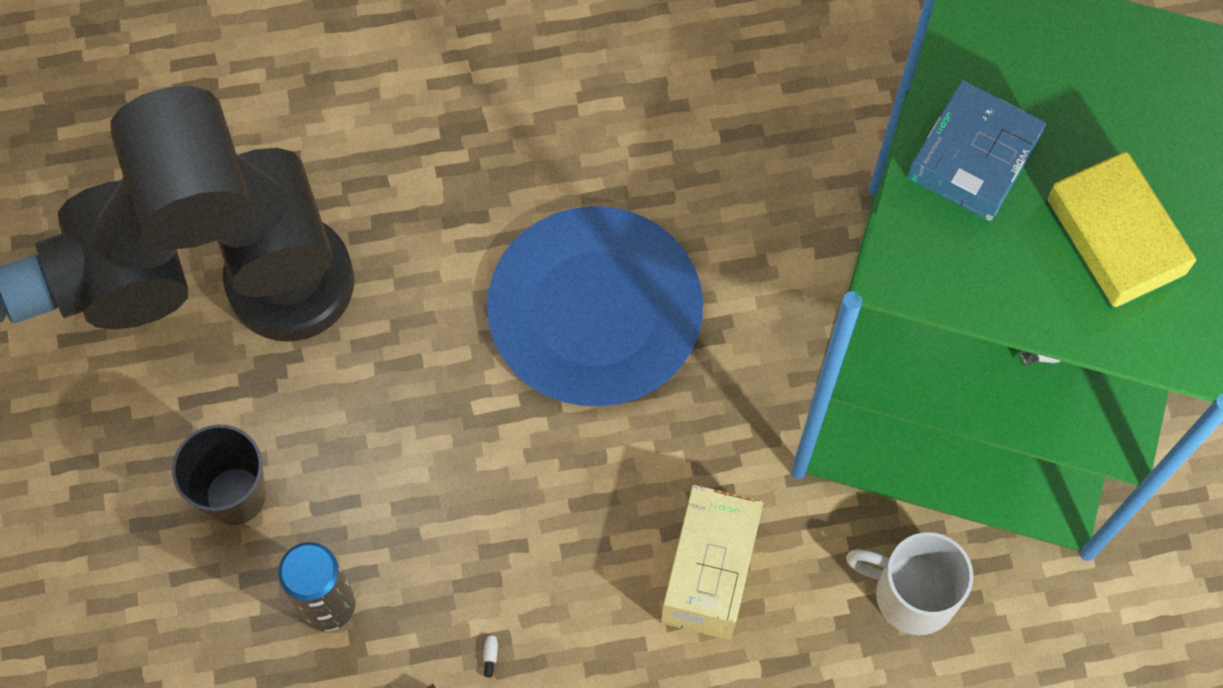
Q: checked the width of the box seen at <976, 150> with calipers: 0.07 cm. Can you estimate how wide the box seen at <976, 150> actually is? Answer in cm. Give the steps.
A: 0.07 cm can't be right, so I'll go by the picture.
Distance from the camera ≈ 147.4 cm
Endpoints: (934, 127), (1019, 172)
Apparent size = sqrt((1019 - 934)^2 + (172 - 127)^2) = 96 px
Focal length ≈ 1940 px
Real size = distance from the camera * apparent size / focal length = 147.4 * 96 / 1940 = 7.3 cm
